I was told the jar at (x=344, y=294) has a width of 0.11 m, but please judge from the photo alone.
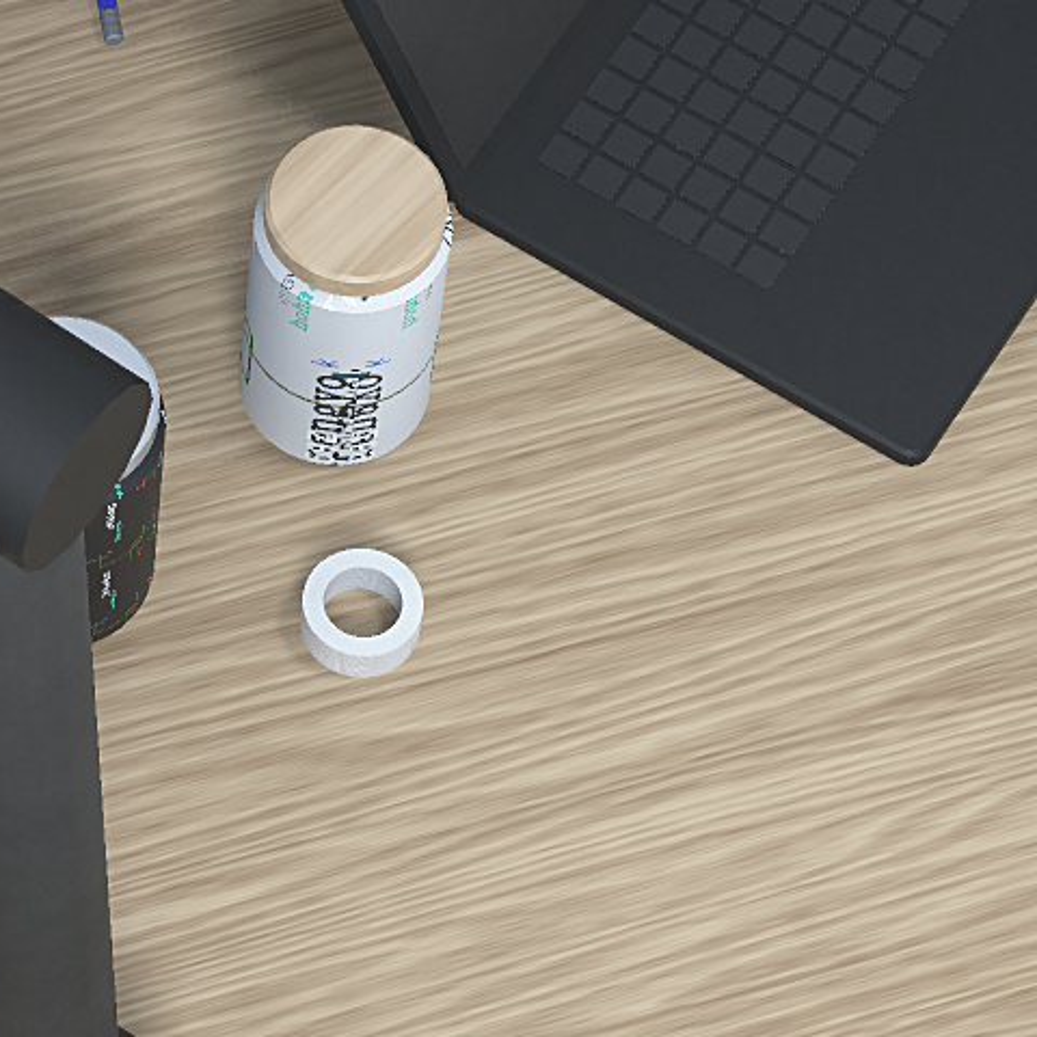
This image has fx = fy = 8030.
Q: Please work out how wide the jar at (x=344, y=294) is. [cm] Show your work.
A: Depth ≈ 316.9 cm
Opposite edges: (249, 285), (441, 304)
Size in the image = √((441 - 249)² + (304 - 285)²) = 193 px
True size = depth × size in the image / focal length = 316.9 × 193 / 8030 = 7.6 cm
